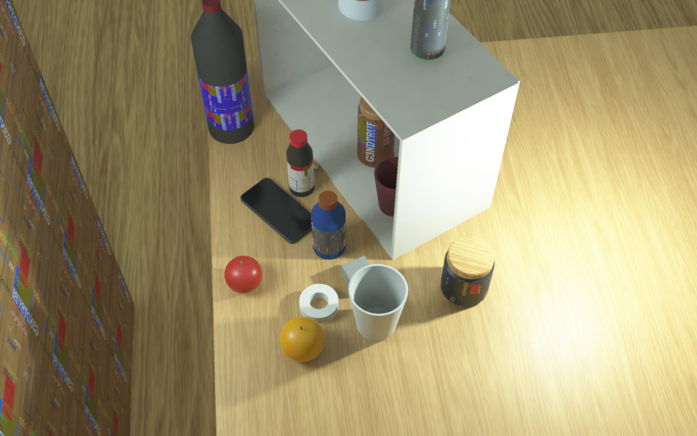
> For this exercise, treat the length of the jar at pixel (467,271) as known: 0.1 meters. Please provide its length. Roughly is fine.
0.1 meters
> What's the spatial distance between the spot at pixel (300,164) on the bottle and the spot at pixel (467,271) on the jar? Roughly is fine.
0.3 meters
